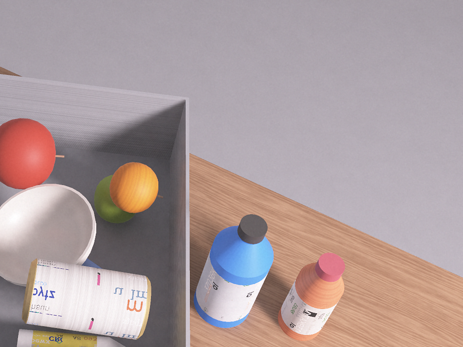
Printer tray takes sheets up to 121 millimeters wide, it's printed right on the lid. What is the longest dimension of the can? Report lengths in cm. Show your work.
Distance ≈ 87.7 cm
Edge pixels: (25, 290), (149, 309)
Size in pixels = √((149 - 25)² + (309 - 290)²) = 125 px
Focal length ≈ 890 px
Real size = distance × size in pixels / focal length = 87.7 × 125 / 890 = 12.3 cm
